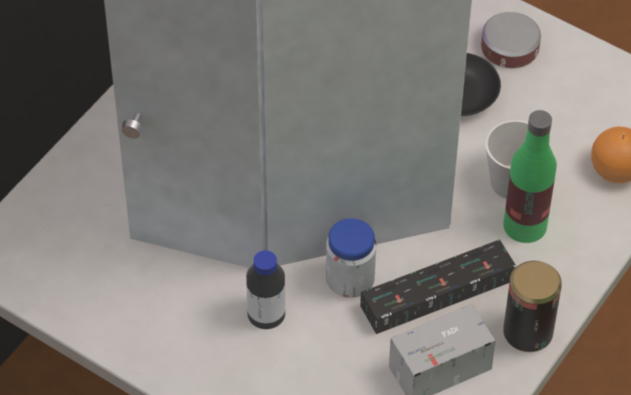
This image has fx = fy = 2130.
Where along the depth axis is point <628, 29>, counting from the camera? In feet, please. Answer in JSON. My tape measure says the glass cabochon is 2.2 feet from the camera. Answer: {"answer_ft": 13.4}
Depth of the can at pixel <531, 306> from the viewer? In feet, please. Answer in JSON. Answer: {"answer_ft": 8.8}
